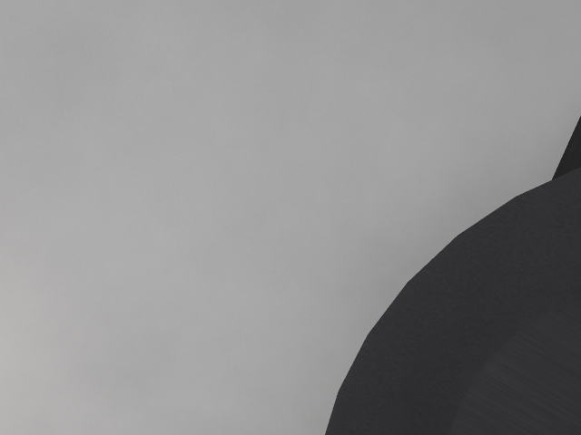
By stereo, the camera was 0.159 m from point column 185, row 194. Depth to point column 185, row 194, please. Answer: 0.159 m.
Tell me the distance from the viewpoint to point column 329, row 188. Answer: 0.16 m.
